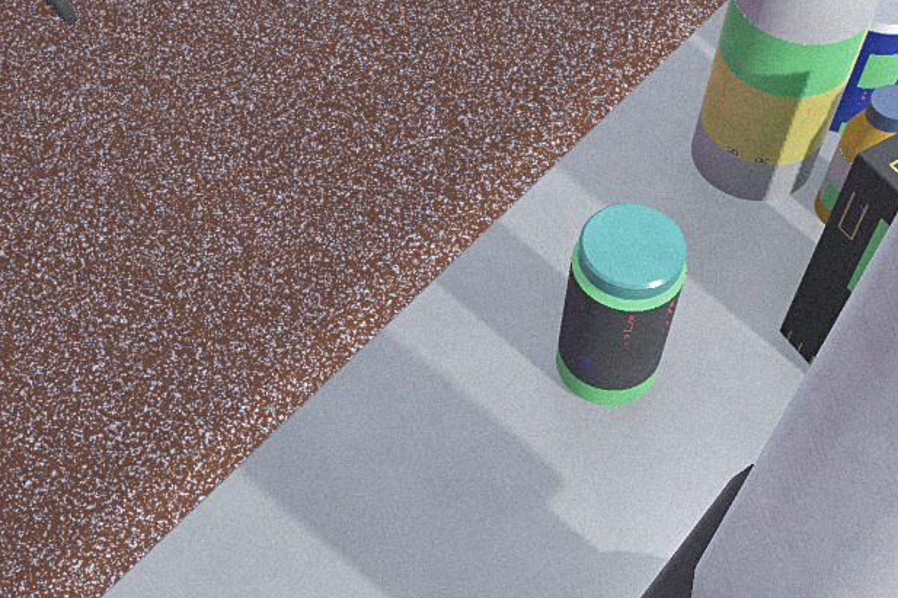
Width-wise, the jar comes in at 6.1 cm.
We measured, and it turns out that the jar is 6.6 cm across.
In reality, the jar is 6.6 cm wide.
